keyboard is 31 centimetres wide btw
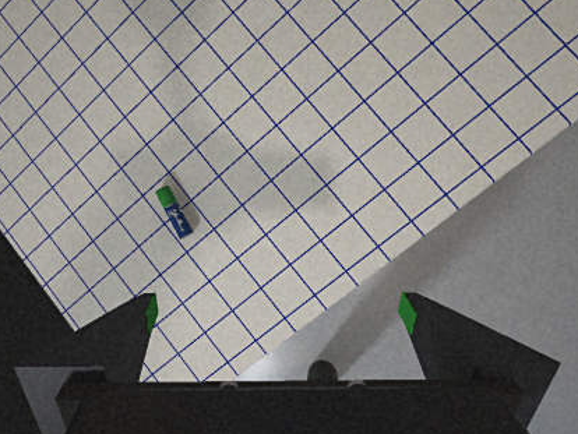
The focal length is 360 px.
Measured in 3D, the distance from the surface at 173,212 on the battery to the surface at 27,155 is 18 centimetres.
